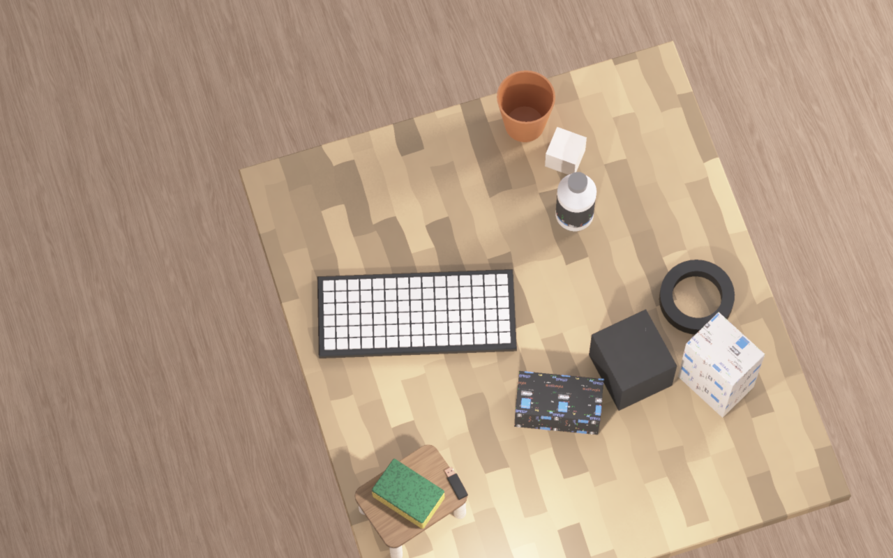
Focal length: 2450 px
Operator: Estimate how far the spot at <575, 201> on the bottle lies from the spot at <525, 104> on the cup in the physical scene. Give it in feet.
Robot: 0.8 feet
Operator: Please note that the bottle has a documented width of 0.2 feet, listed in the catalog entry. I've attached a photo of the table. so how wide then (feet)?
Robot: 0.2 feet
